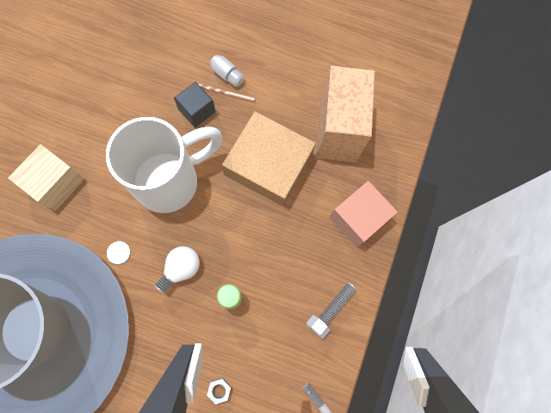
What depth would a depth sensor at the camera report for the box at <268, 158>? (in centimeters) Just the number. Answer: 43.7
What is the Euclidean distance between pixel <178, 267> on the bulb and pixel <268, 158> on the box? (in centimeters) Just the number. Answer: 13.5
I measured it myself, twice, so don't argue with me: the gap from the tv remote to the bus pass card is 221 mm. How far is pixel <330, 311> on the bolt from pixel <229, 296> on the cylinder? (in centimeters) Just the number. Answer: 9.9
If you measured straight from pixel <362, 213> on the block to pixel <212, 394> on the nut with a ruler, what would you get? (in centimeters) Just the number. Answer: 21.8
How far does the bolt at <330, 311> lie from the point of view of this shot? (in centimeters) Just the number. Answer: 42.3
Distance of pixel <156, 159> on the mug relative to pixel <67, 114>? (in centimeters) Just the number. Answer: 11.1
